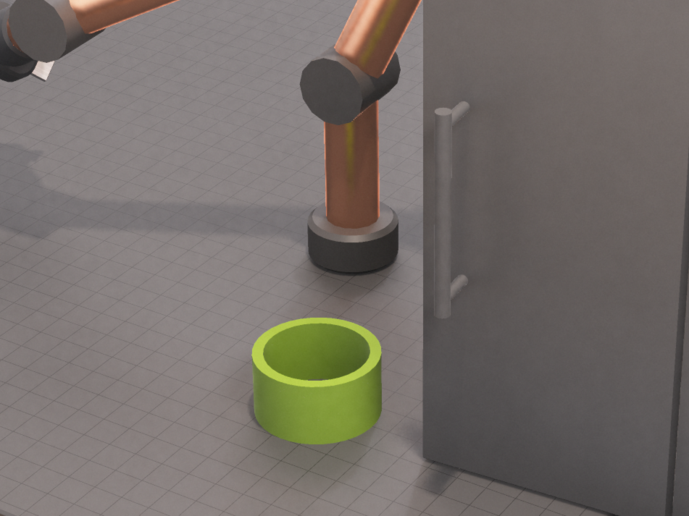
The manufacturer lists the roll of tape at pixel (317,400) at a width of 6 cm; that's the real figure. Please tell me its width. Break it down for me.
Real size = 6.0 cm, as given
Answer: 6.0 cm
